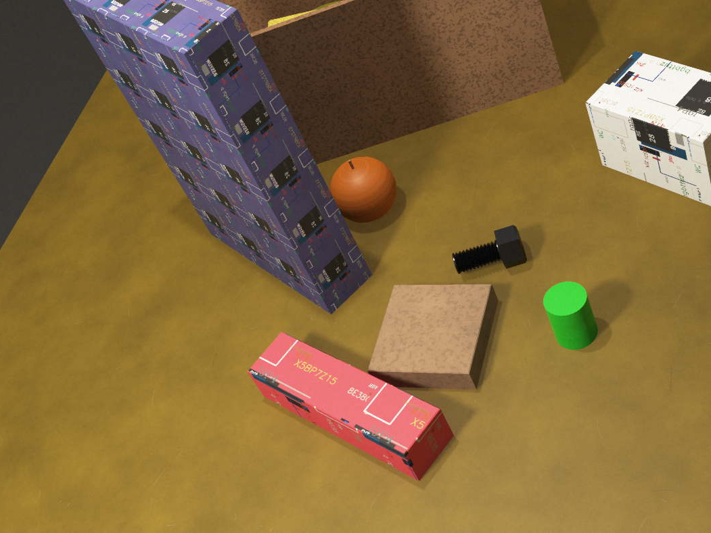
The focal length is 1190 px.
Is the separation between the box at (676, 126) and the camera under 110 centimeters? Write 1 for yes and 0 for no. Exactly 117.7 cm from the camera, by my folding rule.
0
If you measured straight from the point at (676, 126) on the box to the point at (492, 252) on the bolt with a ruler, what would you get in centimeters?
About 22.3 centimeters
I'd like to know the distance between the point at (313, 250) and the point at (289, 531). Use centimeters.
About 29.2 centimeters
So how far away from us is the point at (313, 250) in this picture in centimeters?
About 124.4 centimeters
